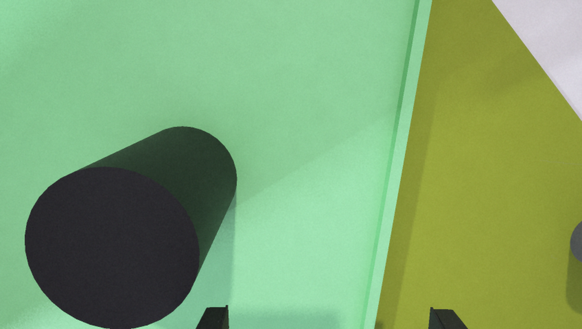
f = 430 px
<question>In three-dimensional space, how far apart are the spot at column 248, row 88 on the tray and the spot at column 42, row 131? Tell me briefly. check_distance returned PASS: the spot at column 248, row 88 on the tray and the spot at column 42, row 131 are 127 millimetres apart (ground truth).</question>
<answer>127 millimetres, going by the figure you gave.</answer>
